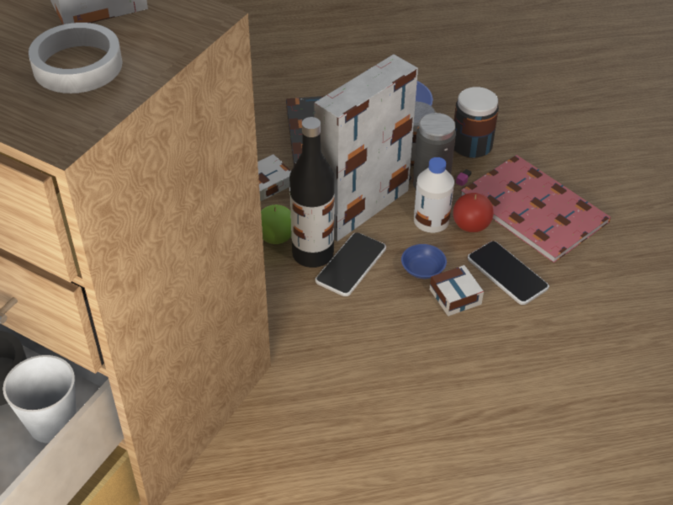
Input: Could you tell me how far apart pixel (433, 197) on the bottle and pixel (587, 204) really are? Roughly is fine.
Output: About 32 cm.
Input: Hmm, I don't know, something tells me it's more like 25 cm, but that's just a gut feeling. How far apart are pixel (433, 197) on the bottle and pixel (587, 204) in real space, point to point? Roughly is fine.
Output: About 32 cm.
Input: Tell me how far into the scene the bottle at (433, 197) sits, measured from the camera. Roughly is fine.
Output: About 180 cm.
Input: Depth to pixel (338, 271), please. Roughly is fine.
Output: About 179 cm.
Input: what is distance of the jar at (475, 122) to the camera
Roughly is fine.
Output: About 194 cm.
